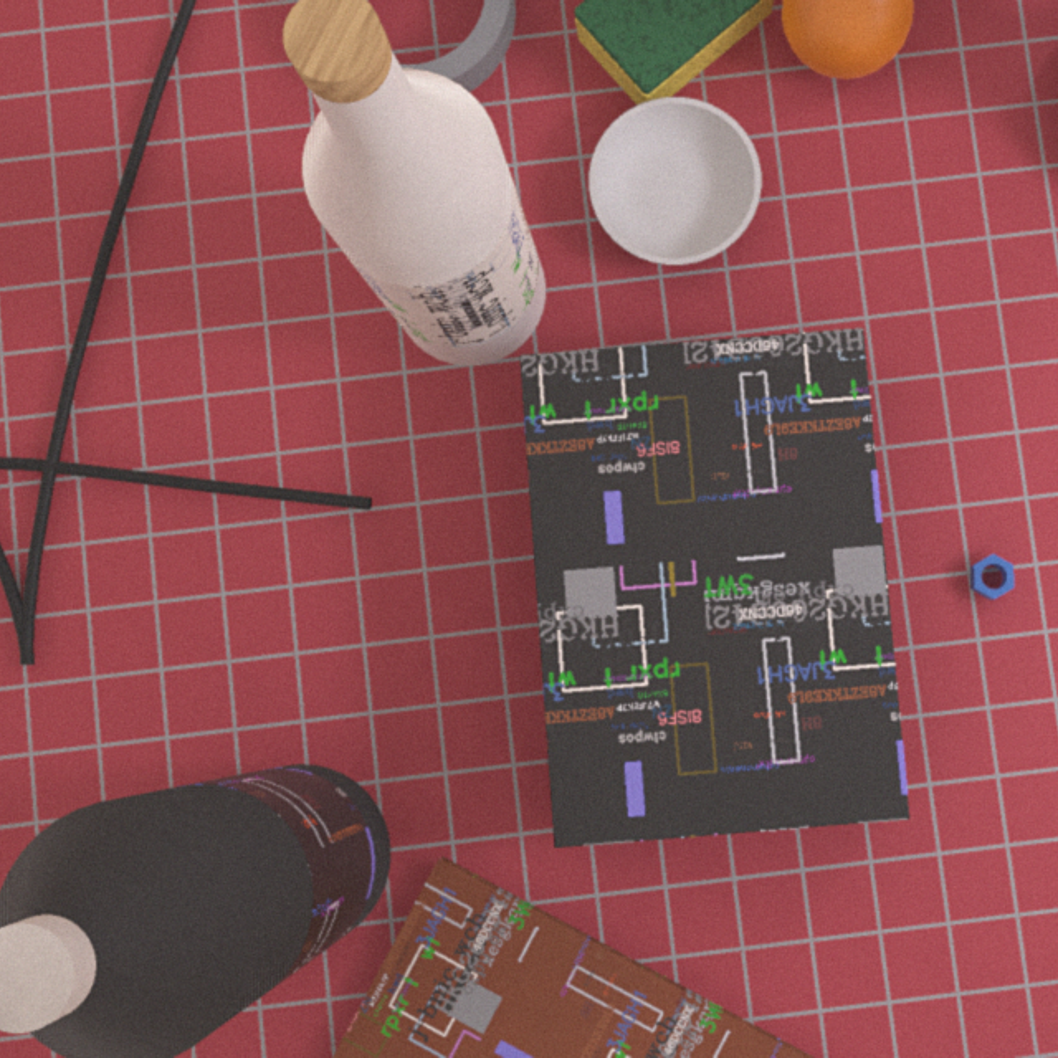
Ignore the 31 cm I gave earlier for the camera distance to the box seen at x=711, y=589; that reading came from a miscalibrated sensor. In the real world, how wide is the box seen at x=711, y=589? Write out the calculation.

Distance from the camera ≈ 68.0 cm
Endpoints: (537, 601), (885, 573)
Apparent span = √((885 − 537)² + (601 − 573)²) = 349 px
Focal length ≈ 1510 px
True span = distance from the camera × apparent span ÷ focal length = 68.0 × 349 ÷ 1510 = 15.7 cm
